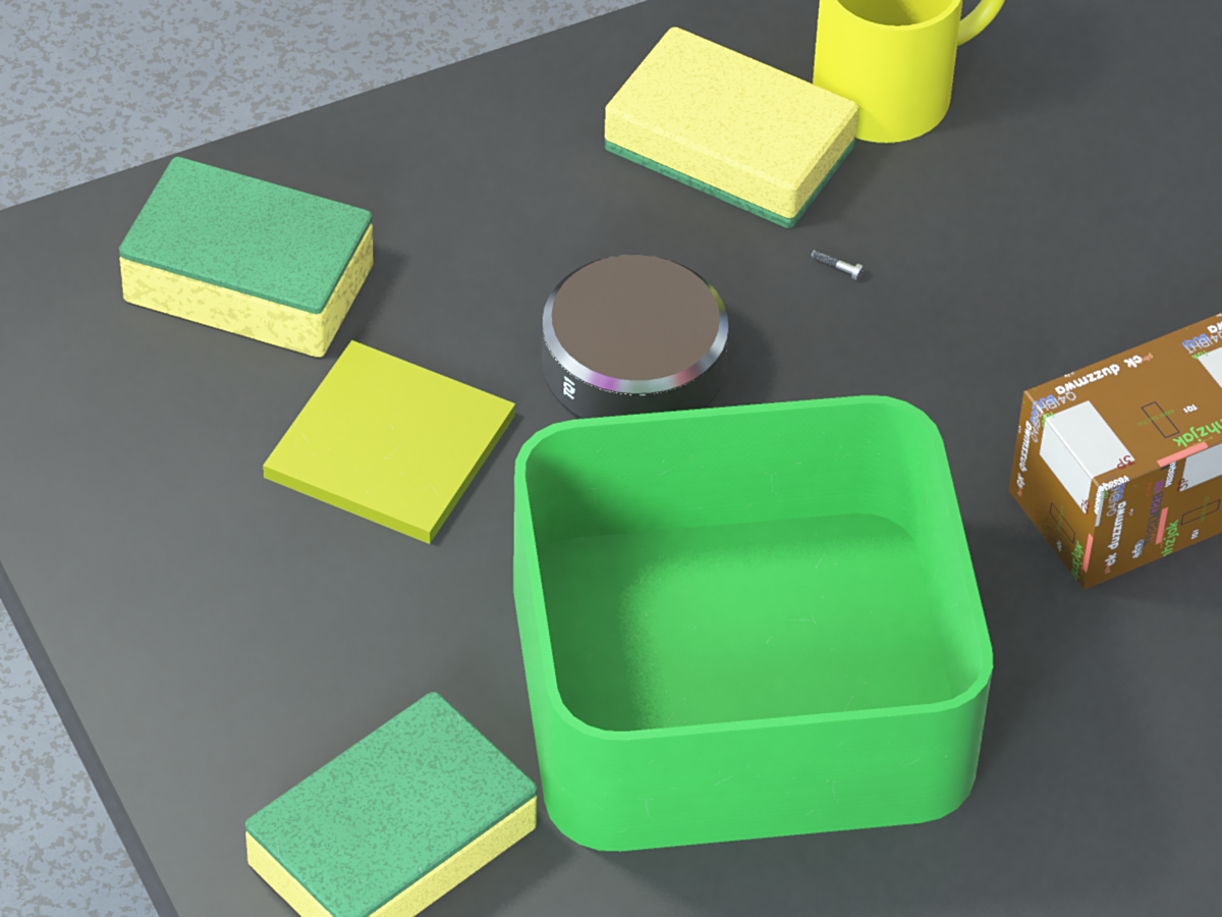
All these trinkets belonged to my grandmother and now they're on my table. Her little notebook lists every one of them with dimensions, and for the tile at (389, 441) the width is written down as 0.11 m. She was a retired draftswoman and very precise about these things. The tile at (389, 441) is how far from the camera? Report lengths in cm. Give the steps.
Physical size = 11.0 cm (given)
Edges: (304, 406), (474, 475)
Size in the image = √((474 - 304)² + (475 - 406)²) = 183 px
Focal length ≈ 4200 px
Depth = focal length · physical size / size in the image = 4200 · 11.0 / 183 = 252.5 cm
